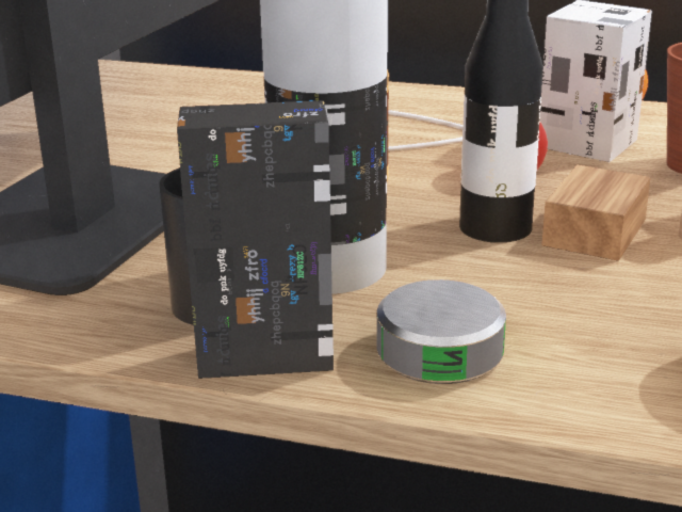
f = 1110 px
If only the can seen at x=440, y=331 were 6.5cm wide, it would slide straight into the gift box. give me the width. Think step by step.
Distance from the camera ≈ 71.6 cm
Endpoints: (377, 331), (504, 331)
Span in pixels = 504 - 377 = 127 px
Actual span = distance from the camera * span in pixels / focal length = 71.6 * 127 / 1110 = 8.2 cm
